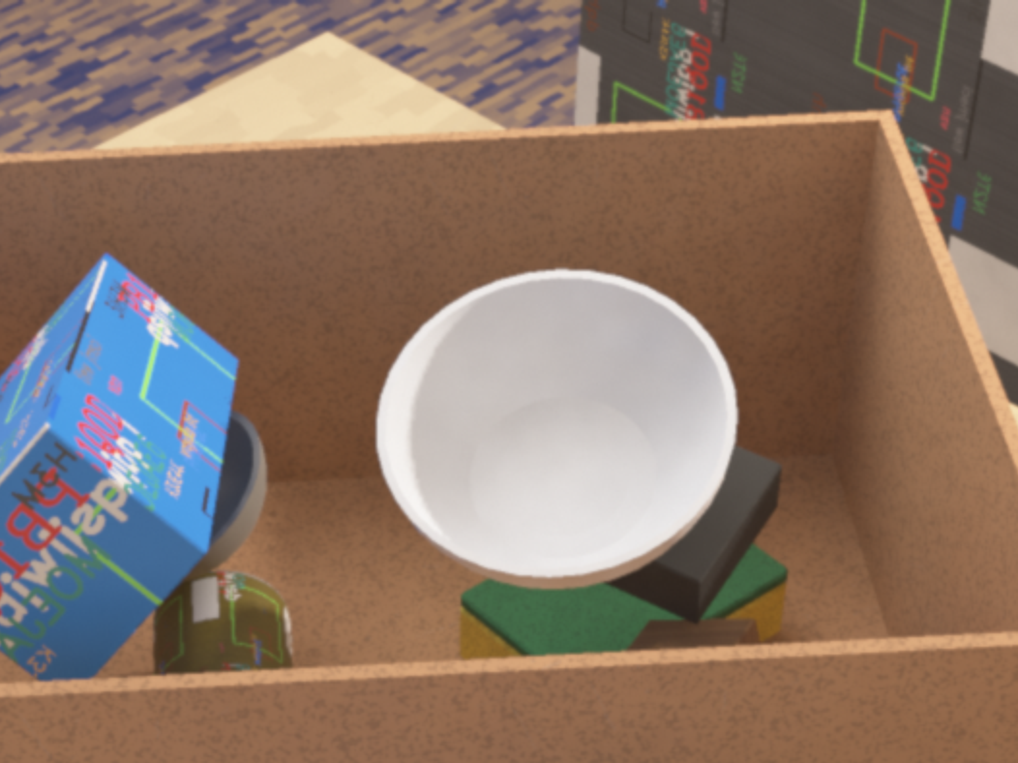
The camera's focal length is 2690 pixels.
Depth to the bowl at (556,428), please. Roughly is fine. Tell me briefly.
The bowl at (556,428) is at a depth of 0.96m.
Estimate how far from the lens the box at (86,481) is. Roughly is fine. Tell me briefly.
The scene depth at the box at (86,481) is 0.83m.
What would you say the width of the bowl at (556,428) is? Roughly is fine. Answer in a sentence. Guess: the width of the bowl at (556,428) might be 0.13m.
The physical width of the bowl at (556,428) comes out to 0.12m.
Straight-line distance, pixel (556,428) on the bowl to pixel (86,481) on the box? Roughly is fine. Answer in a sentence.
The 3D distance between pixel (556,428) on the bowl and pixel (86,481) on the box comes to 0.2m.
